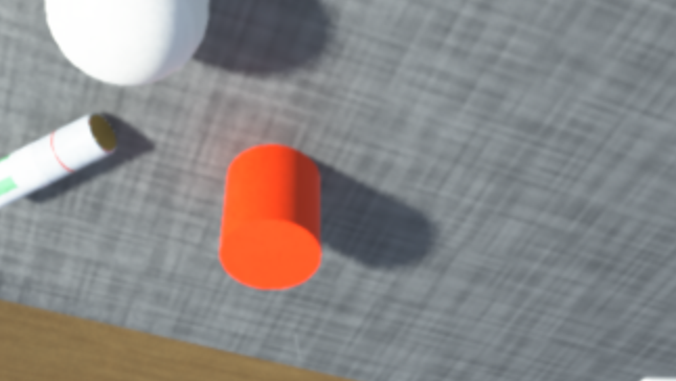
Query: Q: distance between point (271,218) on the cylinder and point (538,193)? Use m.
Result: approx 0.102 metres
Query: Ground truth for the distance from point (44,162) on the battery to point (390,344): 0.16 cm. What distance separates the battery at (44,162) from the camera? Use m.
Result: About 0.301 metres from the camera.
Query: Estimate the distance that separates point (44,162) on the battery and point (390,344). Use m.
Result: That 0.16 cm doesn't fit this picture. I'd estimate 0.162 metres.
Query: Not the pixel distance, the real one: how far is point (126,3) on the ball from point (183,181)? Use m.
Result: About 0.102 metres, straight-line.
